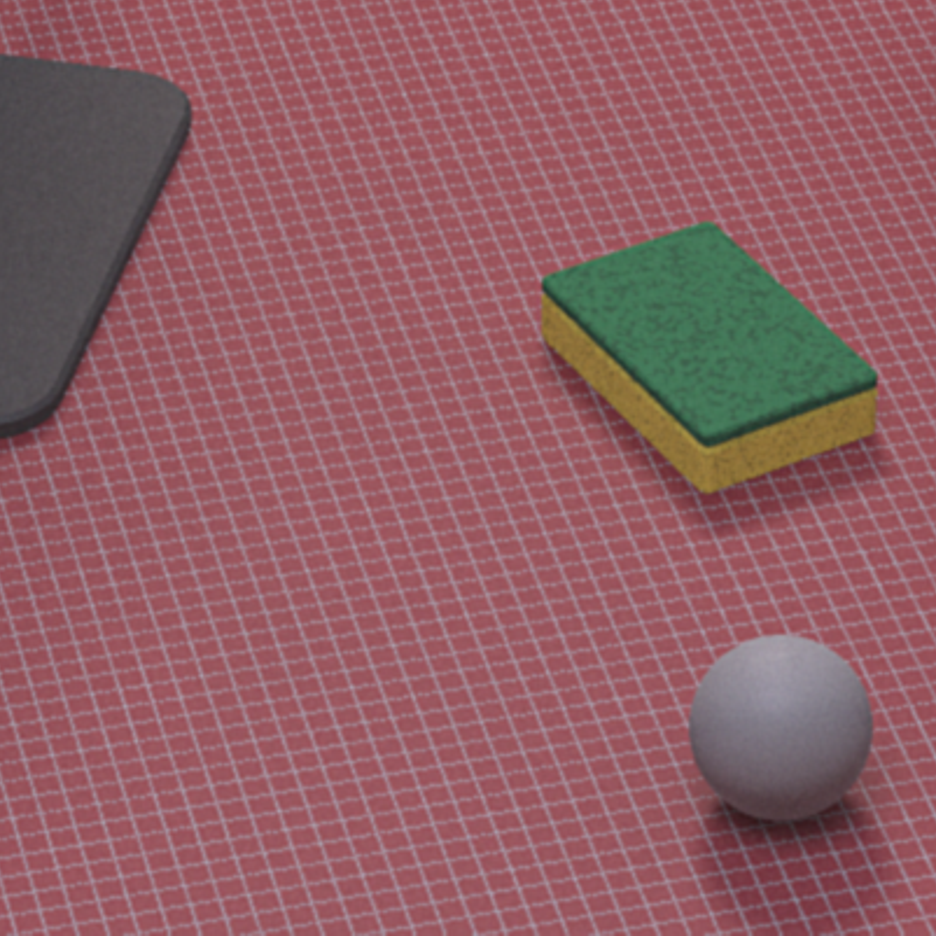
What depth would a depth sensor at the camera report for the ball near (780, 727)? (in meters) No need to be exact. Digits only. 1.8
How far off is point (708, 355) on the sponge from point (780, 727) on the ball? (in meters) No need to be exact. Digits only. 0.2
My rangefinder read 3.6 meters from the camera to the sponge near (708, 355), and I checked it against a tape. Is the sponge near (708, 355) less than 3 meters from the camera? No
